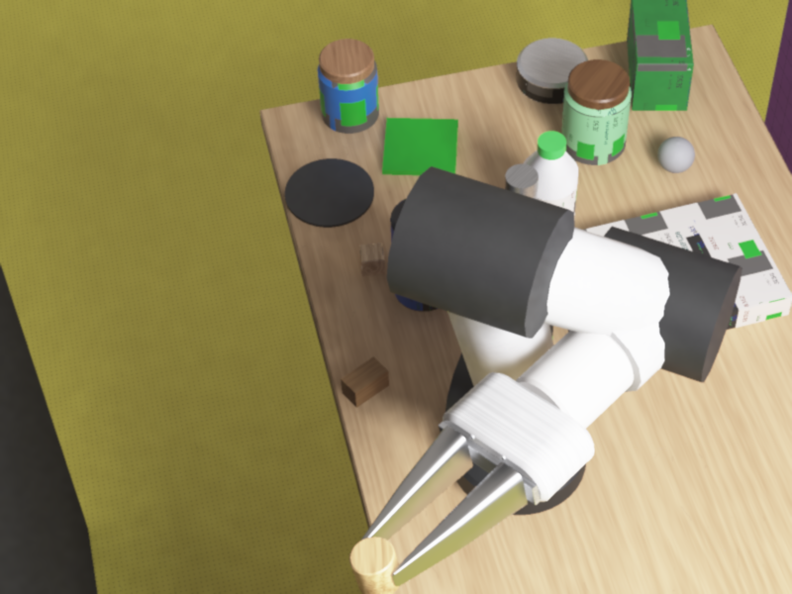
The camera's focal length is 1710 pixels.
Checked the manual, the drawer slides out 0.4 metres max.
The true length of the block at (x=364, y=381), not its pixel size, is 0.05 metres.
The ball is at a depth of 1.92 metres.
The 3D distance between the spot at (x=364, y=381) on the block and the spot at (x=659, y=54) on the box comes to 0.54 metres.
